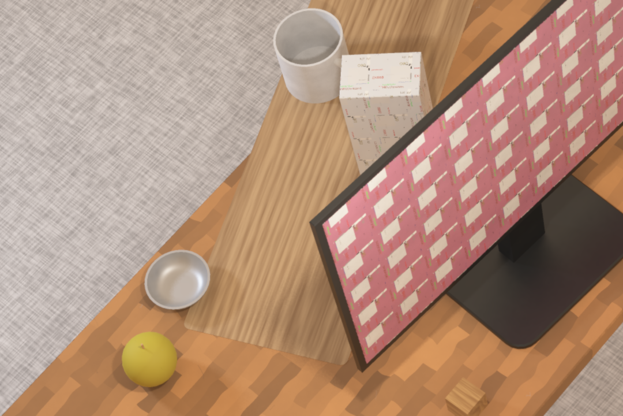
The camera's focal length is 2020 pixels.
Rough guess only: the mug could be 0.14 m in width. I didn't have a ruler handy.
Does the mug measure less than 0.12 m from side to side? Yep
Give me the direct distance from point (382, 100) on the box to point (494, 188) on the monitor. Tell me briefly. About 0.22 m, straight-line.
